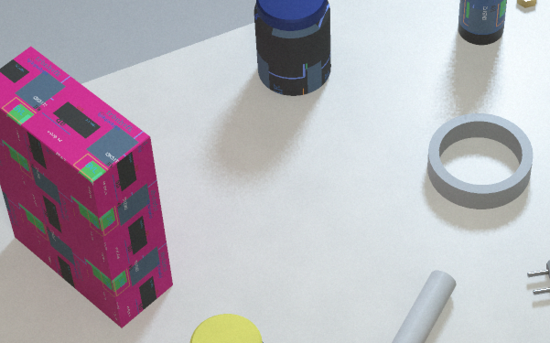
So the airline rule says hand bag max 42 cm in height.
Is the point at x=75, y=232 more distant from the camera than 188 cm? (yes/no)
No

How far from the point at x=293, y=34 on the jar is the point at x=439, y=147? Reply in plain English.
Somewhere around 17 cm.

